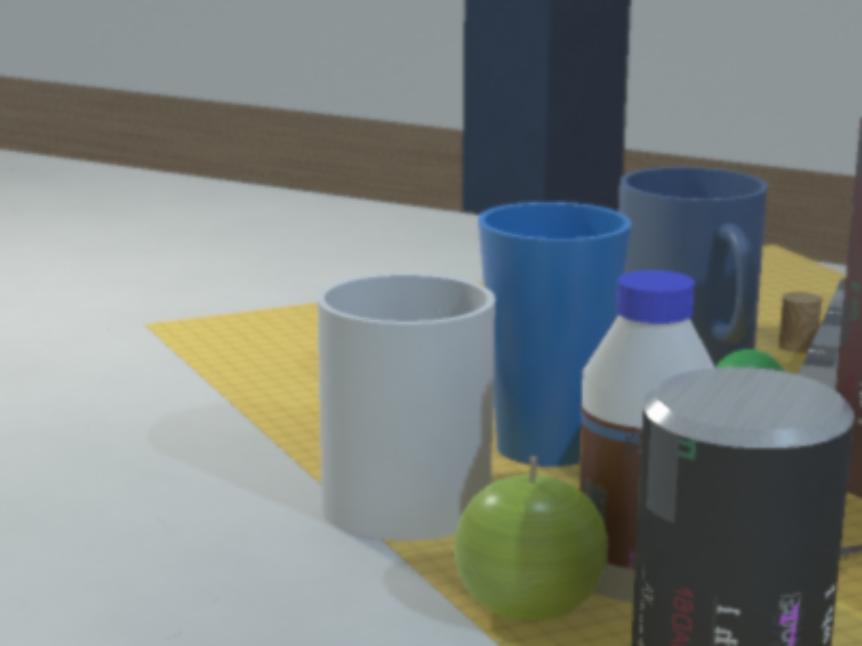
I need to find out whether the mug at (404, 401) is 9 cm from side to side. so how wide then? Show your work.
Depth ≈ 79.5 cm
Edges: (321, 406), (491, 406)
Apparent size = 491 − 321 = 170 px
Focal length ≈ 1840 px
Real size = depth × apparent size ÷ focal length = 79.5 × 170 ÷ 1840 = 7.3 cm
